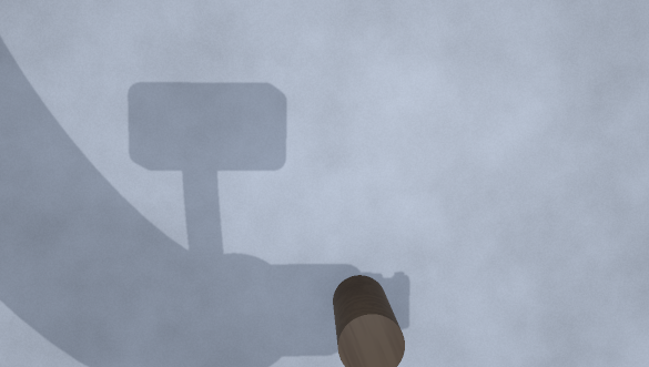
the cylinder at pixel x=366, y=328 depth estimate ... 20.6 cm.
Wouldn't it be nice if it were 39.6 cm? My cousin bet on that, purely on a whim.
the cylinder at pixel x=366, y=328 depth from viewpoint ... 20.6 cm.
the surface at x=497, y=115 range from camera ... 25.6 cm.
